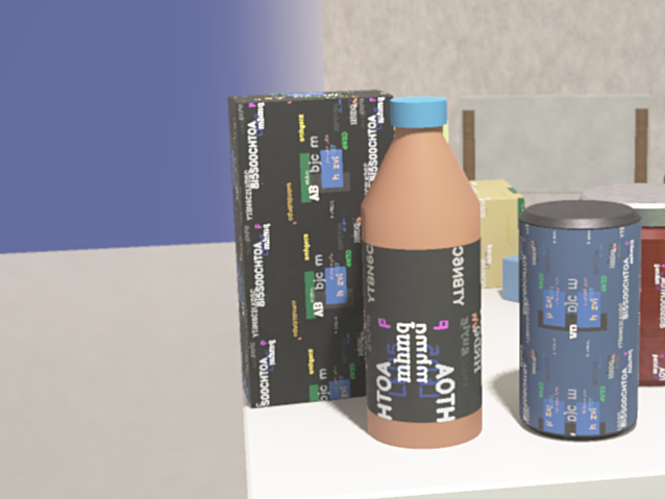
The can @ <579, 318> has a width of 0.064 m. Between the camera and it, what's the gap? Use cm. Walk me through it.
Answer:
Physical size = 6.4 cm (your figure)
Edge pixels: (519, 320), (639, 320)
Size in pixels = 639 - 519 = 120 px
Focal length ~ 1260 px
Depth = focal length * physical size / size in pixels = 1260 * 6.4 / 120 = 67.2 cm
